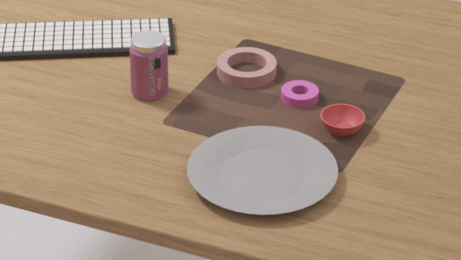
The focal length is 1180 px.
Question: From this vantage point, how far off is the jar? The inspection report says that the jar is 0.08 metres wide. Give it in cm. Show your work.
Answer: True size = 8.0 cm (given)
Opposite edges: (130, 66), (168, 64)
Size in pixels = sqrt((168 - 130)**2 + (66 - 64)**2) = 38 px
Depth = focal length * true size / size in pixels = 1180 * 8.0 / 38 = 248.4 cm
